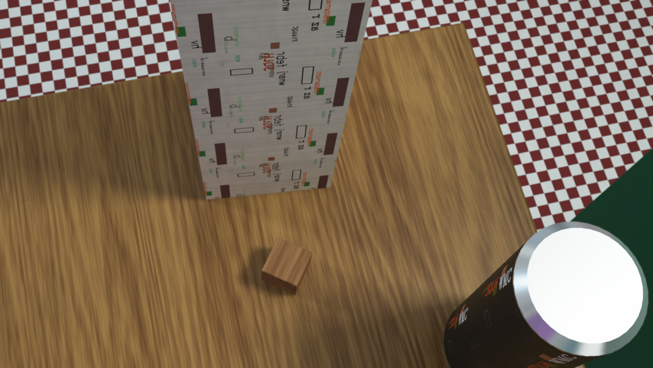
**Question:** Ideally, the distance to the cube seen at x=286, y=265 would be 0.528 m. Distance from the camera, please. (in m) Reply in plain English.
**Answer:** The depth of the cube seen at x=286, y=265 is 0.411 m.

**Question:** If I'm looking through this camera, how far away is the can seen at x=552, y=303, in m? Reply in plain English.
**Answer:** The camera is separated from the can seen at x=552, y=303 by 0.297 m.

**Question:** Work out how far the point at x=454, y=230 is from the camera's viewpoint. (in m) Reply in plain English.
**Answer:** The point at x=454, y=230 has a depth from the camera of 0.447 m.

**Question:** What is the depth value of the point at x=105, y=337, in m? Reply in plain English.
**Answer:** The distance between the lens and the point at x=105, y=337 is 0.411 m.

